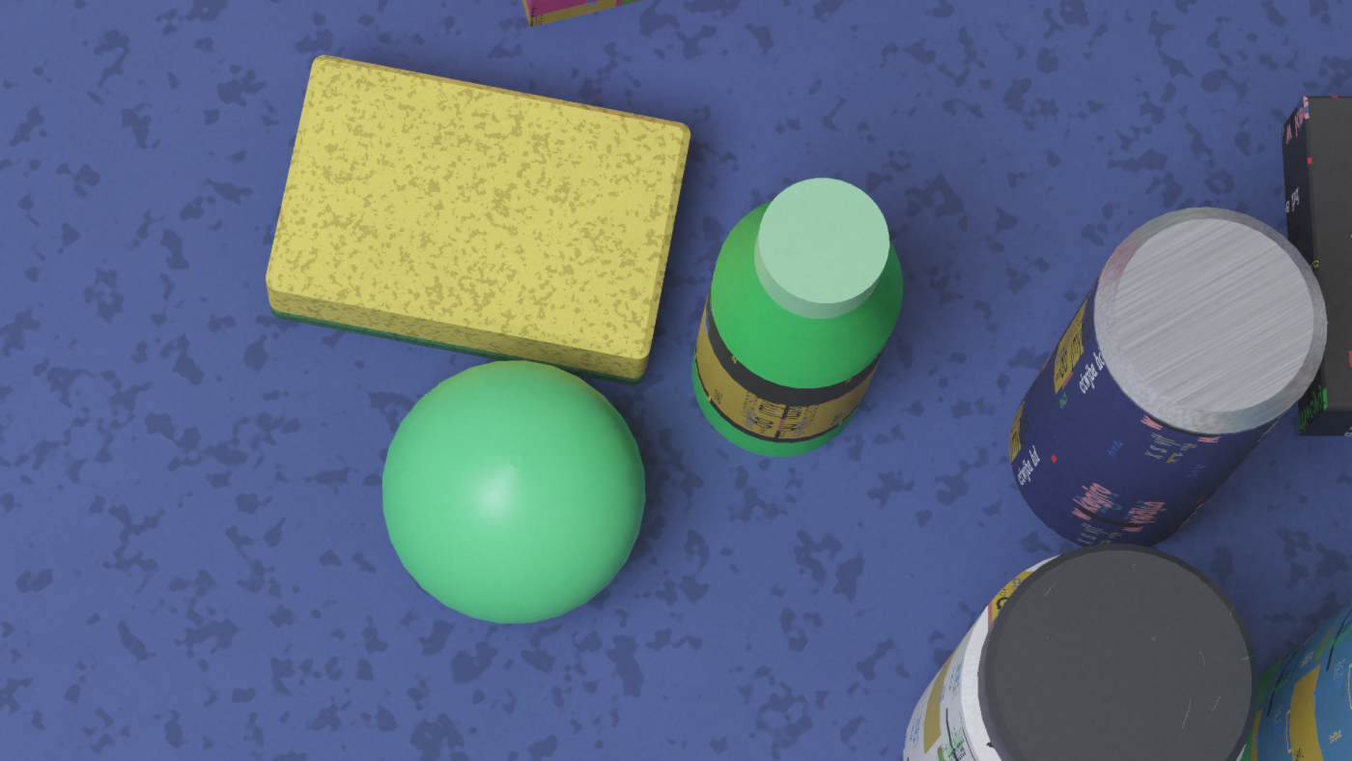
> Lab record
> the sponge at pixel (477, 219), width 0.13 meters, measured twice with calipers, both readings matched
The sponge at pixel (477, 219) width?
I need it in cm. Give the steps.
Physical size = 13.0 cm (your figure)
No estimate is needed, so the answer is 13.0 cm.
